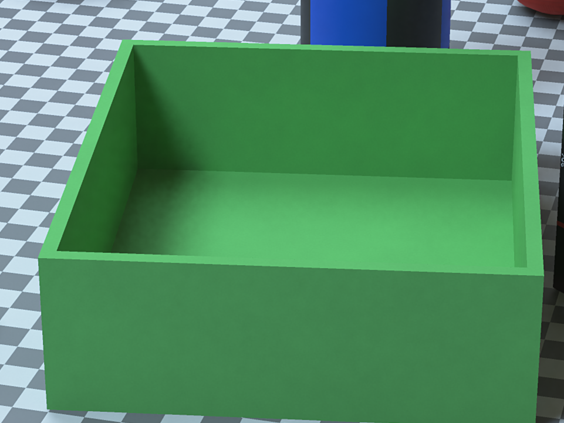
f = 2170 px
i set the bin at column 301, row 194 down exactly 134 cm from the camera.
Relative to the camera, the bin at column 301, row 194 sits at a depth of 134 cm.
